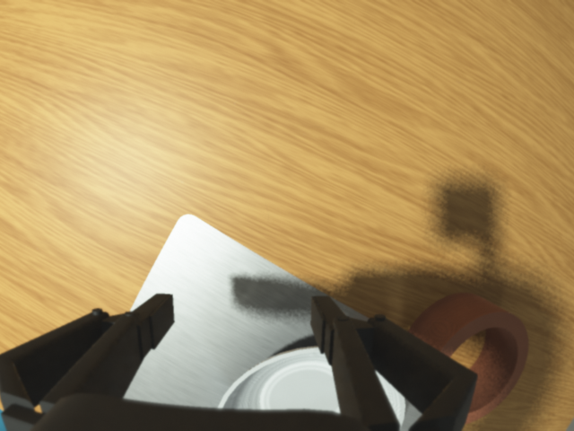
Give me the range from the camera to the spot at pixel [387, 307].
24.8 cm
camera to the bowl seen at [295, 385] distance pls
24.4 cm
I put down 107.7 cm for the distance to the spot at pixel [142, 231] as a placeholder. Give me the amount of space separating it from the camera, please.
22.7 cm
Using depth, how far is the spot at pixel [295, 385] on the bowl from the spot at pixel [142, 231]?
16.4 cm
